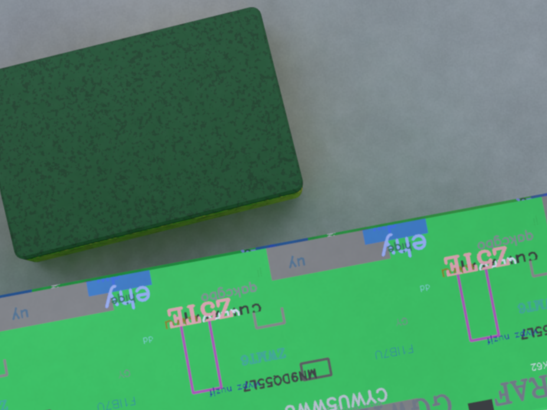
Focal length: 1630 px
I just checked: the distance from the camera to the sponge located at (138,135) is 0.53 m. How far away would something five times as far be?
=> 2.65 m
